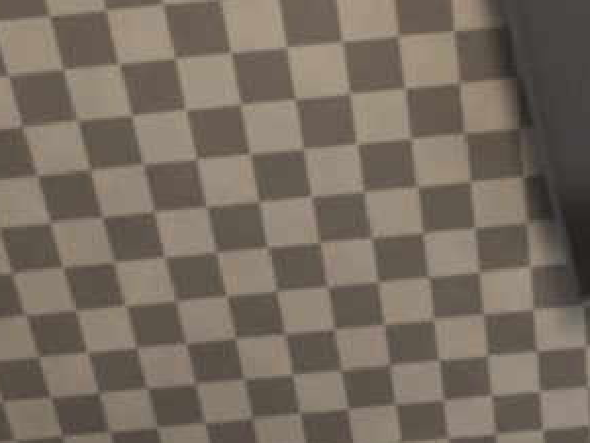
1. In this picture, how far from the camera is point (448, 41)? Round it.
Around 44 cm.
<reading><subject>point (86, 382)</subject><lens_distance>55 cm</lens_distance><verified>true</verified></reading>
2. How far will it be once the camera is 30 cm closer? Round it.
25 cm.
